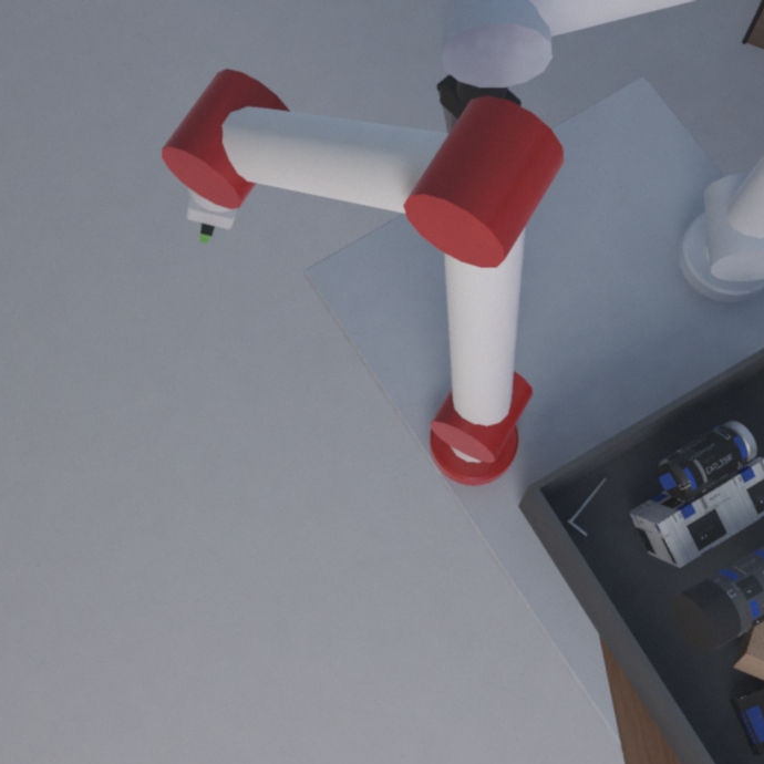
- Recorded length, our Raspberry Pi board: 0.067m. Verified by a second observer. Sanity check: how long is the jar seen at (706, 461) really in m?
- 0.13m
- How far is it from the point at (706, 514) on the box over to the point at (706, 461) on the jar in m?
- 0.07m
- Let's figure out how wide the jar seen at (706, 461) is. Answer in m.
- 0.06m
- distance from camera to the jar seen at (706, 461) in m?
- 1.41m
